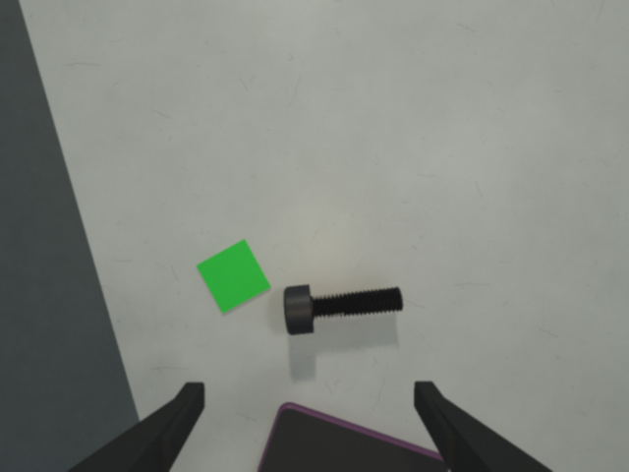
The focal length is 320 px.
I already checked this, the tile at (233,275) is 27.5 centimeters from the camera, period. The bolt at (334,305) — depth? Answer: roughly 25.1 centimeters
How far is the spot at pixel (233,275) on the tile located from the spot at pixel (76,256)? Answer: roughly 115.4 centimeters
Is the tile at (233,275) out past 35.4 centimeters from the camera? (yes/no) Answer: no
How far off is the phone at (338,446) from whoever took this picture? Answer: roughly 27.1 centimeters
